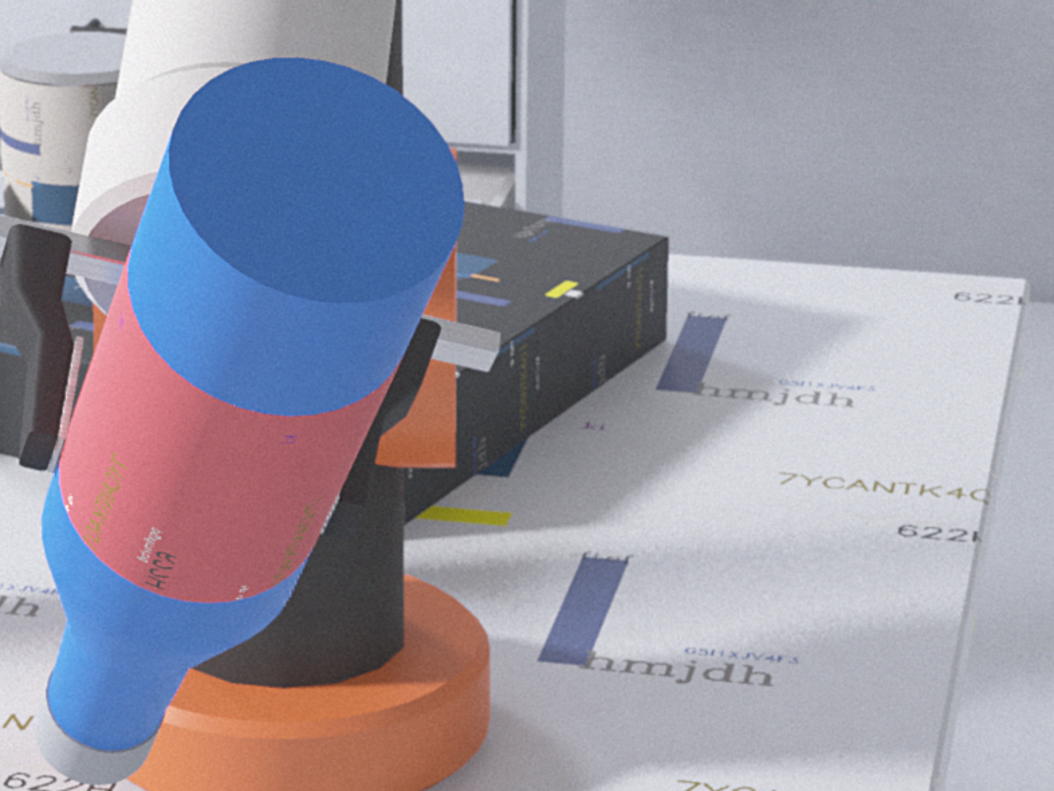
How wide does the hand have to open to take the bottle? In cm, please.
5.9
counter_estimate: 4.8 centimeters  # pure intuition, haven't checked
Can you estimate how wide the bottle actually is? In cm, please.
5.9
